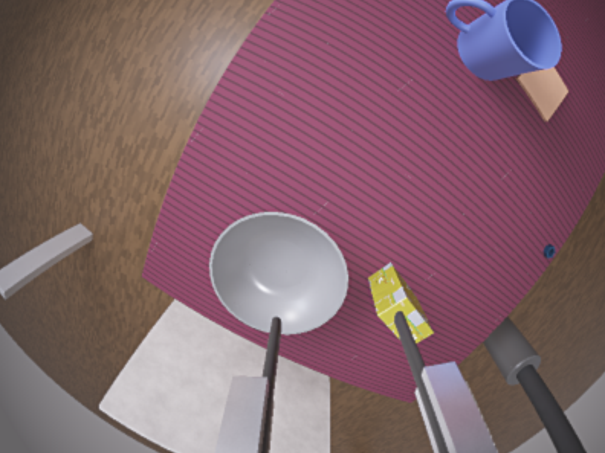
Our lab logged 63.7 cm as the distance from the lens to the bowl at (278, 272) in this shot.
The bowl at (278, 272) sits 63.7 cm from the camera.
